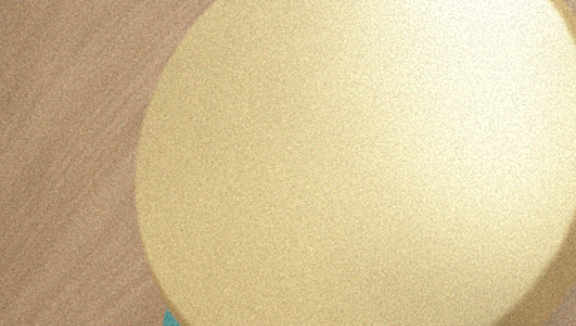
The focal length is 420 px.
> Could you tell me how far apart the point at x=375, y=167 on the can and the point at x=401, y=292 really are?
0.6 inches
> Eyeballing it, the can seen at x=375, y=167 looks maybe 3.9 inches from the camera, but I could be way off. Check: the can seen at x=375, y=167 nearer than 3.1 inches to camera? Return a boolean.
true
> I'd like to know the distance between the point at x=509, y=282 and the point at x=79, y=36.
15.4 inches
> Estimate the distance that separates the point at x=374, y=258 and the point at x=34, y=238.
12.5 inches
